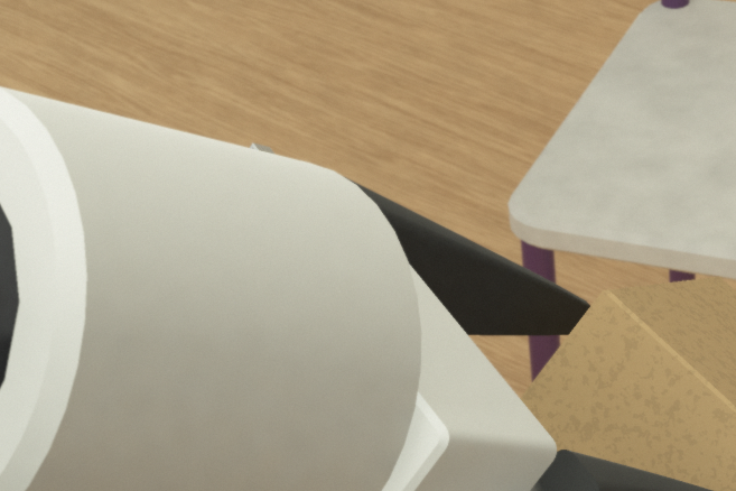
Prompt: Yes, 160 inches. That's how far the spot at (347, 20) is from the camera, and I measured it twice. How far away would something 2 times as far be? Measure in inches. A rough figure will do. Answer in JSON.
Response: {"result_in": 320}

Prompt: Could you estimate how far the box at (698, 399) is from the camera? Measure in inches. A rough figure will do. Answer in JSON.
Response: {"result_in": 23}

